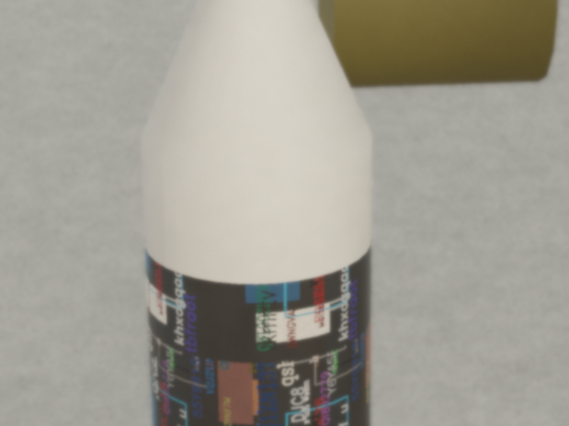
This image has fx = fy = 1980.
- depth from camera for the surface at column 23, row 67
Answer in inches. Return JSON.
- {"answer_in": 170.3}
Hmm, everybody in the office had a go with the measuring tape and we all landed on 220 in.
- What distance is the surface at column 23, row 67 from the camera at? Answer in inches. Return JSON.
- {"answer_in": 220}
